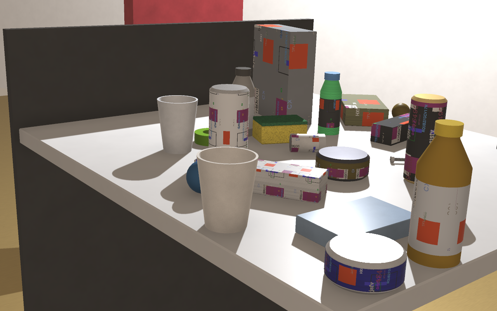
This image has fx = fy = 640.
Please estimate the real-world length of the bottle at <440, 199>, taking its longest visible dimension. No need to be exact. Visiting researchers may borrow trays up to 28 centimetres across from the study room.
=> 16 centimetres
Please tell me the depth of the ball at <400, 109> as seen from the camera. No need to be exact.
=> 138 centimetres
